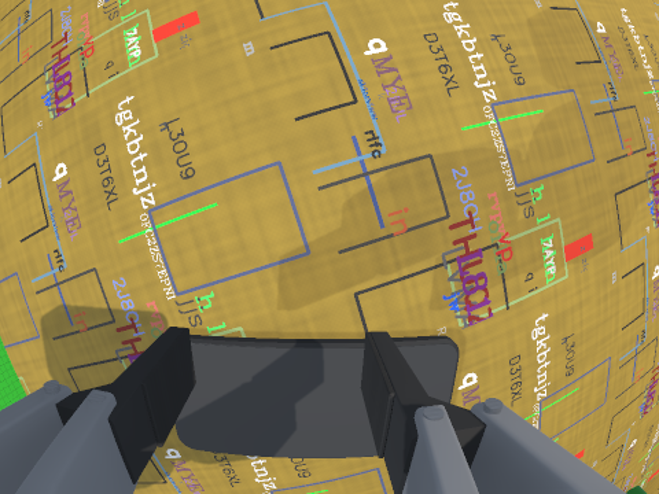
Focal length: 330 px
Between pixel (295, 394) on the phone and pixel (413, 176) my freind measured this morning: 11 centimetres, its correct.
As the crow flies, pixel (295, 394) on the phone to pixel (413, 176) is 11 centimetres.
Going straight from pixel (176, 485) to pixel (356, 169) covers 21 centimetres.
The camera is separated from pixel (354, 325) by 15 centimetres.
